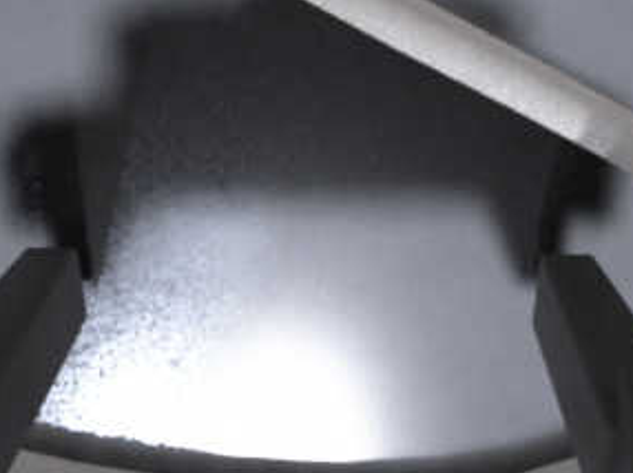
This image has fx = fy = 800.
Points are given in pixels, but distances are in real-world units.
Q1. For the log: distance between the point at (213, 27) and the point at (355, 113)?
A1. Close to 2.1 cm.

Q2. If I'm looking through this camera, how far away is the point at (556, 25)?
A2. Estimated at 9.5 cm.

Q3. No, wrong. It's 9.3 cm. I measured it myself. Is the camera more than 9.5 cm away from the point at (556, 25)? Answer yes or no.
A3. no

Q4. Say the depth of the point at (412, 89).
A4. That's 9.7 cm.

